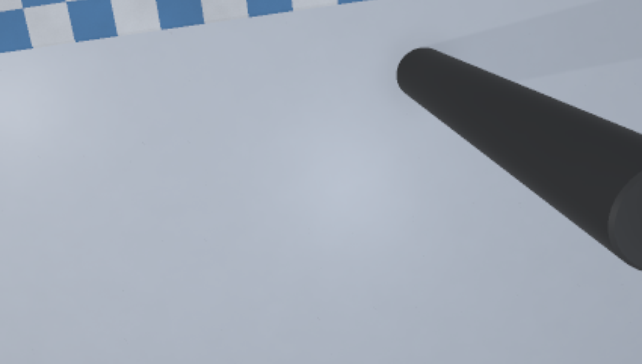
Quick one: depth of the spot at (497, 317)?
Estimated at 1307 millimeters.
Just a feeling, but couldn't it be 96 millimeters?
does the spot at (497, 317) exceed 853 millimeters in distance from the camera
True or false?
true
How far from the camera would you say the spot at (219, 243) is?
The camera is 1190 millimeters from the spot at (219, 243).
